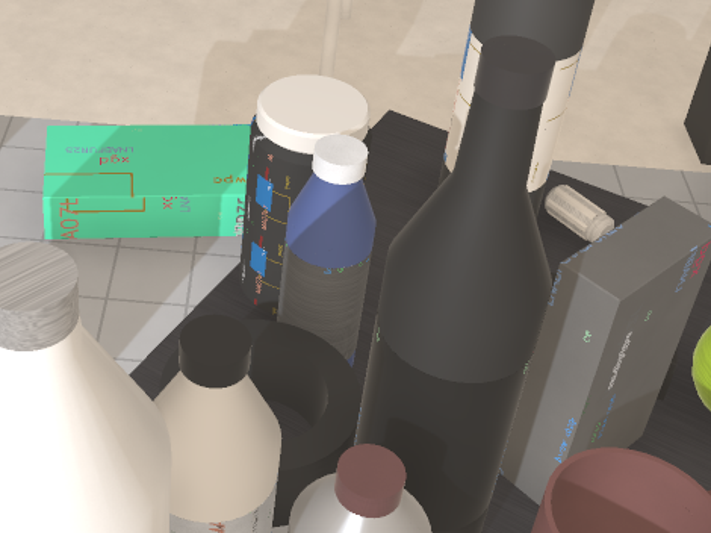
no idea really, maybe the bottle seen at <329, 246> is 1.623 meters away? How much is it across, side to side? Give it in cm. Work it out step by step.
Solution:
Distance from the camera ≈ 68.0 cm
Endpoints: (285, 241), (369, 254)
Apparent span = √((369 - 285)² + (254 - 241)²) = 85 px
Focal length ≈ 1170 px
Actual span = distance from the camera · apparent span / focal length = 68.0 · 85 / 1170 = 4.9 cm
